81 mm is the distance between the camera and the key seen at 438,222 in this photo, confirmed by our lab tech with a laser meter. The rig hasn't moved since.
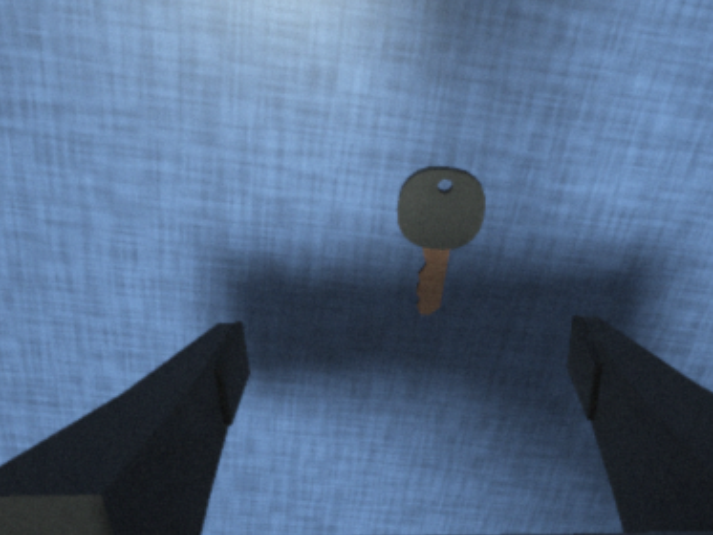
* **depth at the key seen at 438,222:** 81 mm
